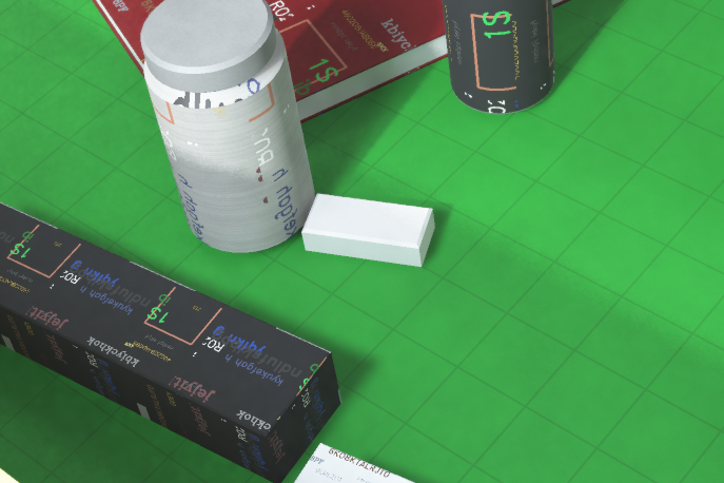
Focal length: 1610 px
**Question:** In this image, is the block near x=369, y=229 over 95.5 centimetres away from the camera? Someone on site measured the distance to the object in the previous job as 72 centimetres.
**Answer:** No

